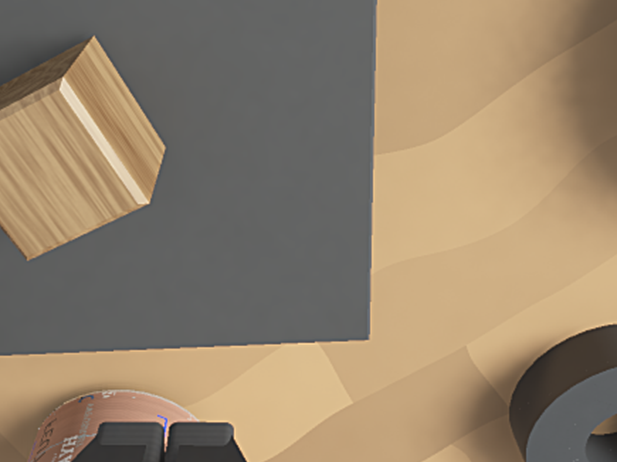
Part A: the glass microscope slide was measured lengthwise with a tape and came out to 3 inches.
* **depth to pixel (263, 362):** 9.9 inches
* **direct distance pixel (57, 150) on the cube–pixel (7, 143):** 0.3 inches
